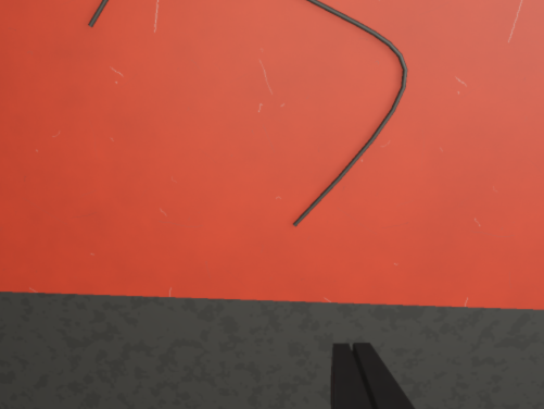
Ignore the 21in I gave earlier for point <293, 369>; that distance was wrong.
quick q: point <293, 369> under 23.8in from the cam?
Yes.
